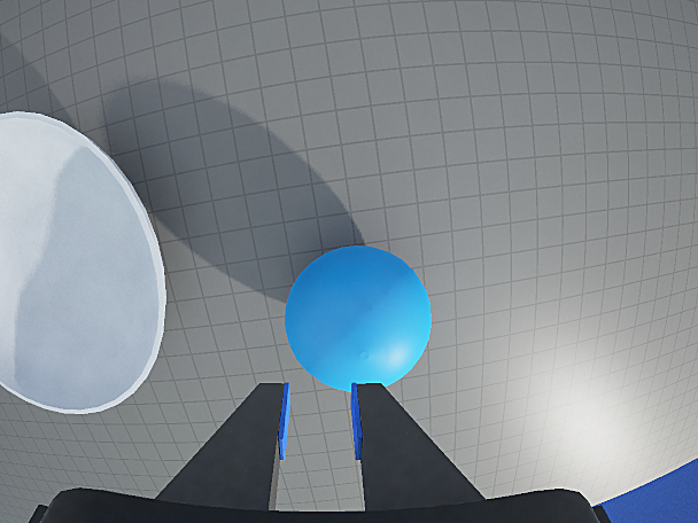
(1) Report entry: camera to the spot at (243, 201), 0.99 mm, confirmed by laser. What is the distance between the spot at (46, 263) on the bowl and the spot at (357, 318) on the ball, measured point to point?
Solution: Roughly 187 mm in a straight line.
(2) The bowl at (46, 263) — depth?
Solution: Somewhere near 201 mm.
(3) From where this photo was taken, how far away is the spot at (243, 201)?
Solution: I think there's been a mix-up: it looks like 203 mm, not 0.99 mm.
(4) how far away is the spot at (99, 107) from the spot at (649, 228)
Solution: I get 333 mm.
